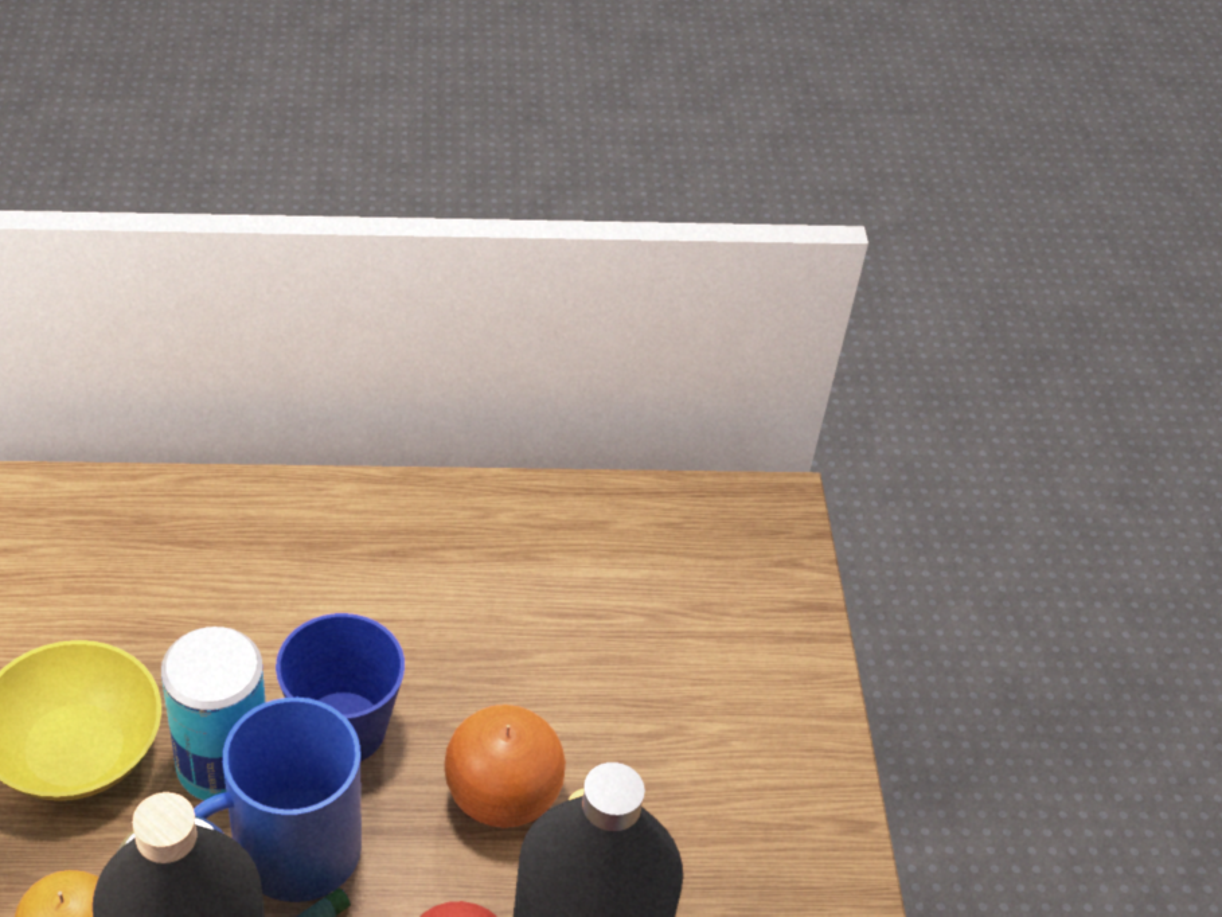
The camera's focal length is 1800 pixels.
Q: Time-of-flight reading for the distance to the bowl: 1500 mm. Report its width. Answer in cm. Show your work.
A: Distance from the camera = 150.0 cm (given)
Edges: (4, 782), (131, 655)
Apparent size = sqrt((131 - 4)**2 + (782 - 655)**2) = 180 px
True size = distance from the camera * apparent size / focal length = 150.0 * 180 / 1800 = 15.0 cm
